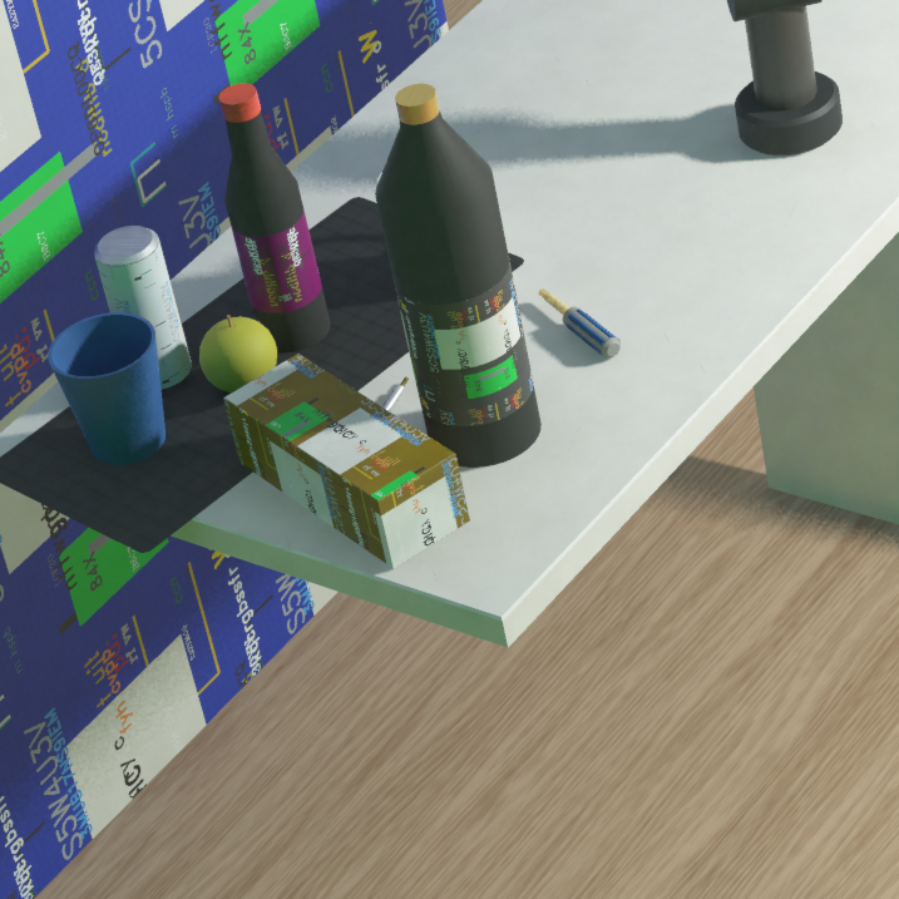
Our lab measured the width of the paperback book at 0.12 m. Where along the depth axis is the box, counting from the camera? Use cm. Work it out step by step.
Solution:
Actual span ≈ 9.5 cm
Edge pixels: (311, 510), (381, 408)
Span in pixels = sqrt((381 - 311)^2 + (510 - 408)^2) = 124 px
Focal length ≈ 3670 px
Depth = focal length * actual span / span in pixels = 3670 * 9.5 / 124 = 281.2 cm
